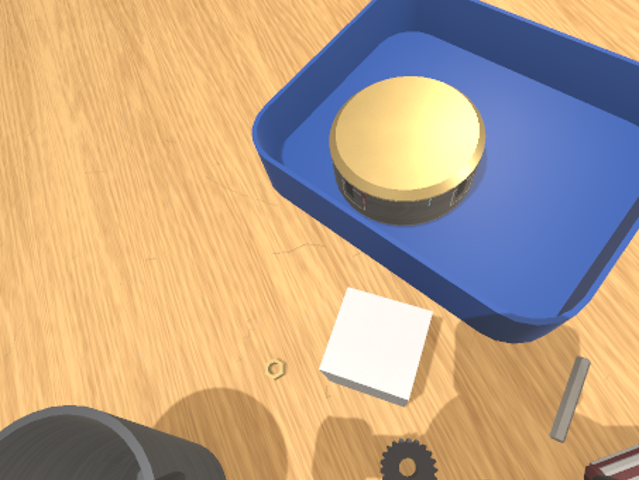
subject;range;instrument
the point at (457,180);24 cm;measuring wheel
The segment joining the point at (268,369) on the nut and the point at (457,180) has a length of 15.5 cm.
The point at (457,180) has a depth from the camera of 24 cm.
